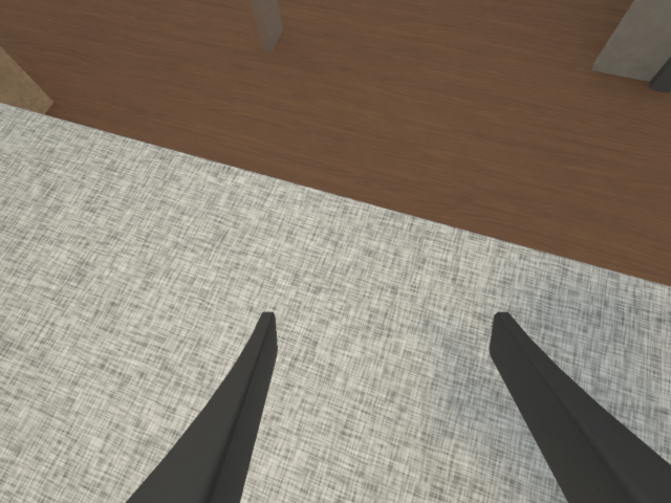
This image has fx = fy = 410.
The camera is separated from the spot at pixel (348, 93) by 1561 mm.
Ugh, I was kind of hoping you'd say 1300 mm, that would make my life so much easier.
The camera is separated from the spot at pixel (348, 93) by 1561 mm.
